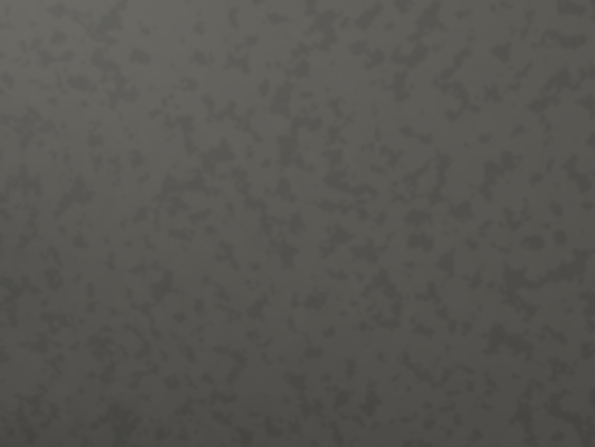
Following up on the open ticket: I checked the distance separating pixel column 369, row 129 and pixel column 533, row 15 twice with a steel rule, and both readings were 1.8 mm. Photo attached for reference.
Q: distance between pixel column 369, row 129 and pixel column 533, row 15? 1.8 mm can't be right. It looks like about 51 mm.
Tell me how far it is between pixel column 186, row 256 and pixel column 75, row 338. approx 45 mm
